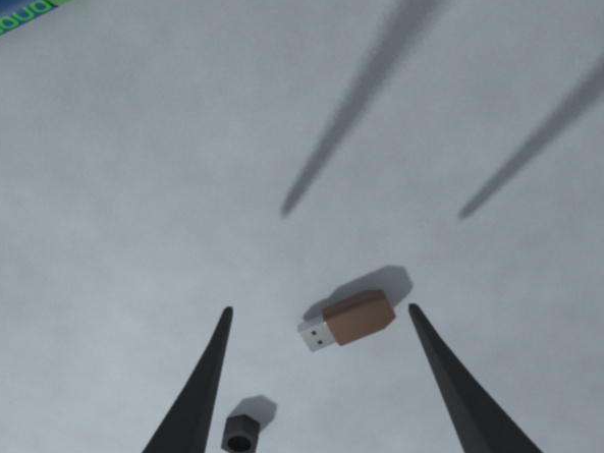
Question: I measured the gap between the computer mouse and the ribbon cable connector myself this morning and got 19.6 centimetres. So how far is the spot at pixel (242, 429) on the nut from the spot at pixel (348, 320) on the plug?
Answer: Roughly 7.5 centimetres.

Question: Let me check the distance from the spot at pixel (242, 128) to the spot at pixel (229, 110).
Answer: Roughly 0.7 centimetres.

